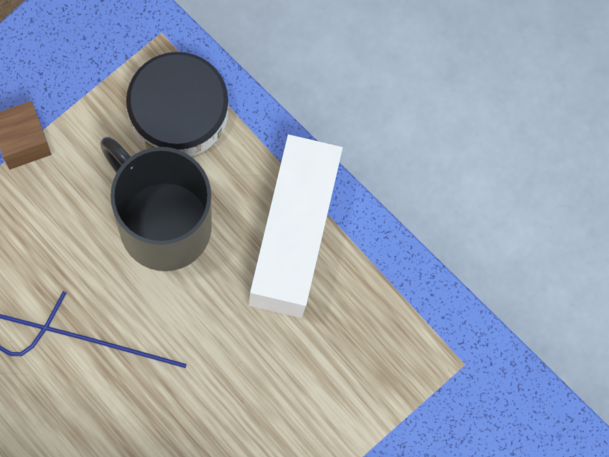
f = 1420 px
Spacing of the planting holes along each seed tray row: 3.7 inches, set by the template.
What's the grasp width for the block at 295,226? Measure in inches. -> 2 inches or so.
